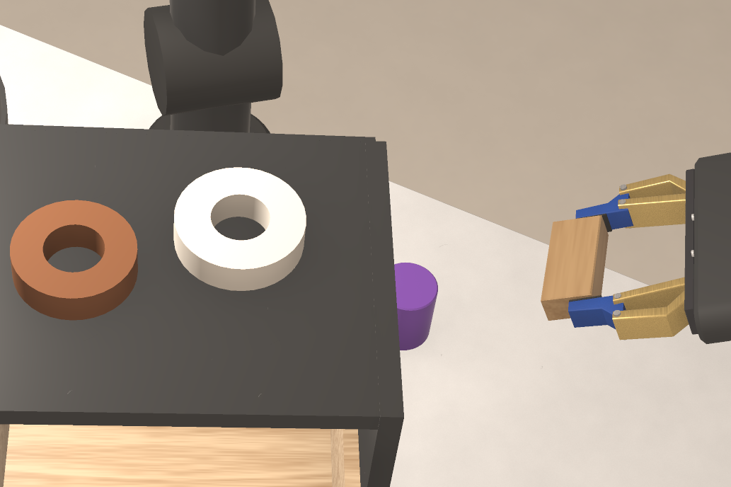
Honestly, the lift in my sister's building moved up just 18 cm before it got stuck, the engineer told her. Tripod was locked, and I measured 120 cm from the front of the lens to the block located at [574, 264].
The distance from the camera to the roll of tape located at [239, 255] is 98 cm.
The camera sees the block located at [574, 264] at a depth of 120 cm.
